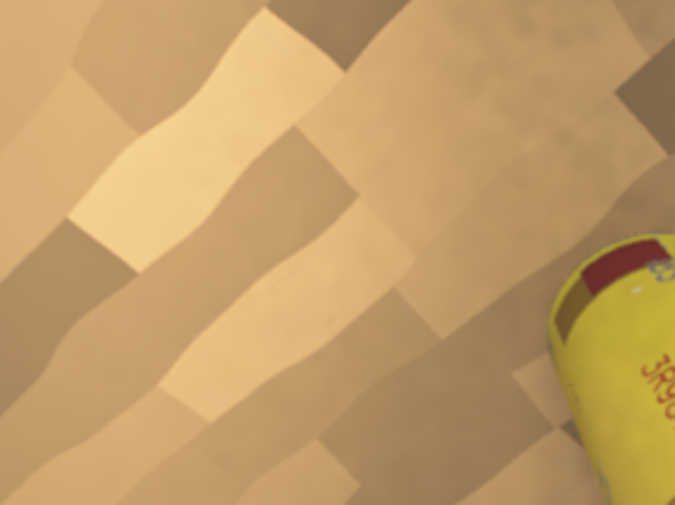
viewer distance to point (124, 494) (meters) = 0.308
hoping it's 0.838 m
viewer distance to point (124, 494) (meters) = 0.308
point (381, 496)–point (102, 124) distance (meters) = 0.163
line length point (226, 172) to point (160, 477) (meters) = 0.121
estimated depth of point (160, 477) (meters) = 0.304
